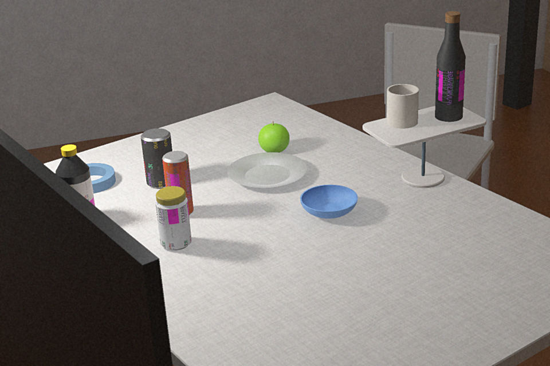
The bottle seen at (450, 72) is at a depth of 1.91 meters.
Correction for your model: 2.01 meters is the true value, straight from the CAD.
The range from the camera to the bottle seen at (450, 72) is 2.01 meters.
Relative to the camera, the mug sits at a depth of 2.02 meters.
